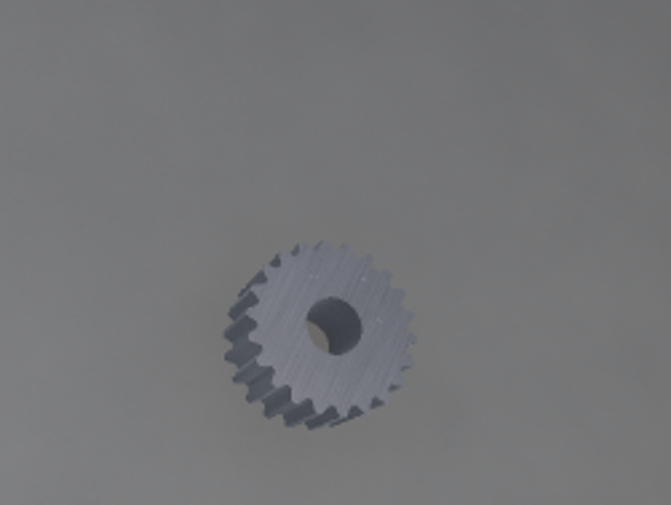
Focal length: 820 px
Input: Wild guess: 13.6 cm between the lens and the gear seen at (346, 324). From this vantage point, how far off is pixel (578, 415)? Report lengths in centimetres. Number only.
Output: 23.5
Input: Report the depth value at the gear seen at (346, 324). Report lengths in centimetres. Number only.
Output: 20.2
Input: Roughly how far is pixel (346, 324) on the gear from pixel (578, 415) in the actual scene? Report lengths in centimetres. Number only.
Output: 7.7
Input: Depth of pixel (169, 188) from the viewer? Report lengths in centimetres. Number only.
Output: 21
